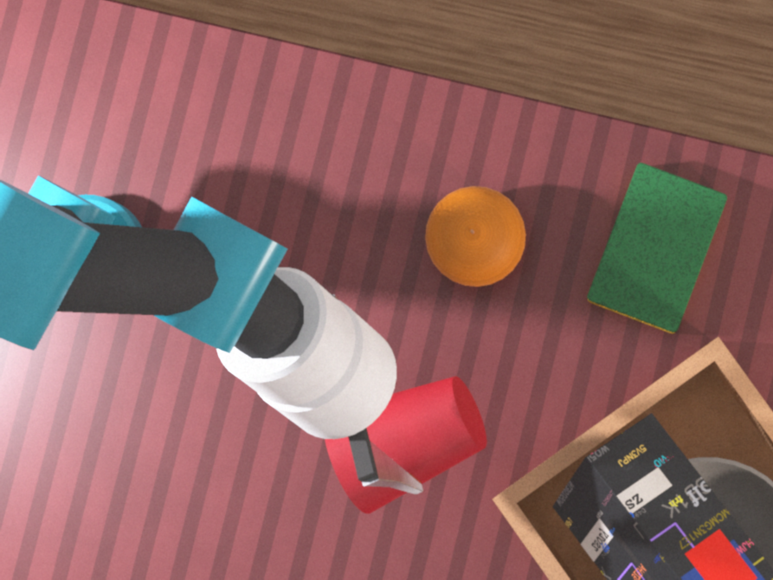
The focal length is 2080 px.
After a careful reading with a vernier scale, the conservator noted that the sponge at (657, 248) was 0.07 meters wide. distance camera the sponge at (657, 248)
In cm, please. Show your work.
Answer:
Physical size ≈ 7.0 cm (as stated)
Endpoints: (612, 231), (701, 265)
Size in pixels = √((701 − 612)² + (265 − 231)²) = 95 px
Depth = focal length × physical size ÷ size in pixels = 2080 × 7.0 ÷ 95 = 153.3 cm
